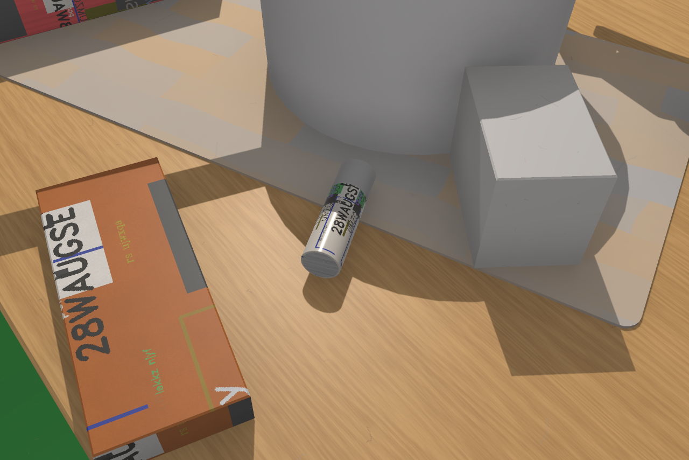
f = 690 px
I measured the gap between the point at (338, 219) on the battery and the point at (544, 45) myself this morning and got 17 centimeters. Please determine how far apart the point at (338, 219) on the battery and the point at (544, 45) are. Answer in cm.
17
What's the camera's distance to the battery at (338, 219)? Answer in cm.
38.6
